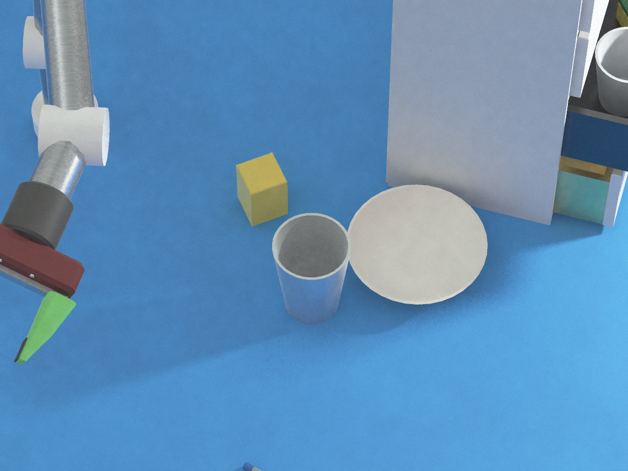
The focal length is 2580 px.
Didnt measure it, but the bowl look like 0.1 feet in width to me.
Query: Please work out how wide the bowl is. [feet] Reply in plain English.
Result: The true width of the bowl is 0.5 feet.
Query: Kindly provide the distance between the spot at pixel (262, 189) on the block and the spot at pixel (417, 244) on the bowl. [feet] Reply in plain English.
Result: A string stretched from the spot at pixel (262, 189) on the block to the spot at pixel (417, 244) on the bowl would measure 0.6 feet.
